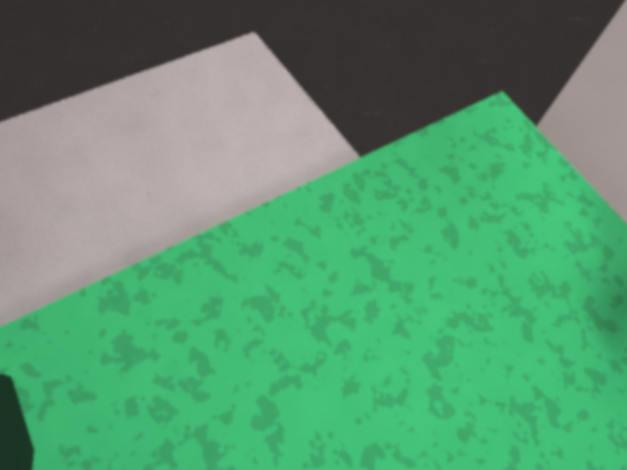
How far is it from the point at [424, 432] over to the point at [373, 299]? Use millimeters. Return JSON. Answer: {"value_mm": 29}
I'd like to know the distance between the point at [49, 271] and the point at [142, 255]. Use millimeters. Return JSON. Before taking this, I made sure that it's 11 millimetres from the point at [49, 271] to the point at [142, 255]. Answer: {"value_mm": 11}
